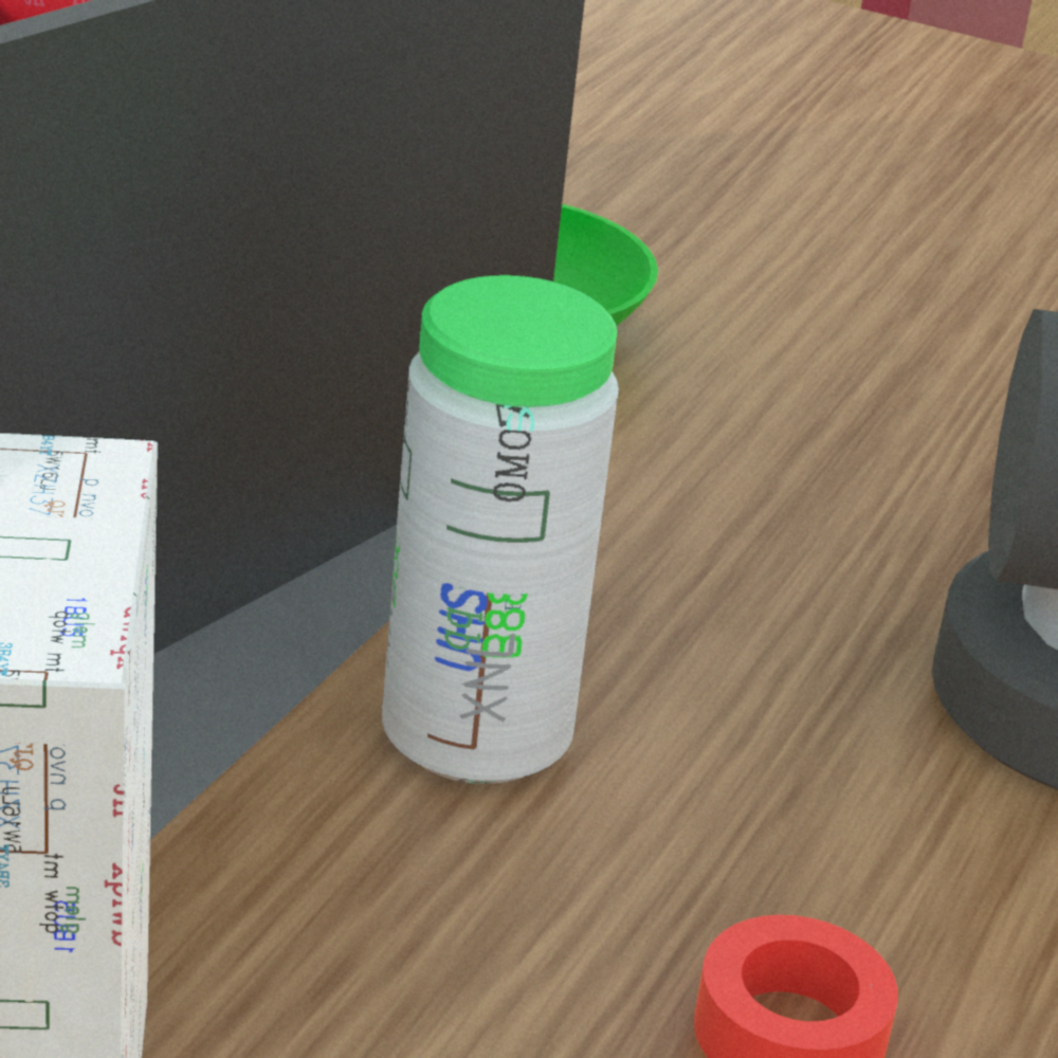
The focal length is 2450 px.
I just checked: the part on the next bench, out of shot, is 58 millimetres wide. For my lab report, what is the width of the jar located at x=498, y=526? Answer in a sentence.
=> That'd be about 58 millimetres.
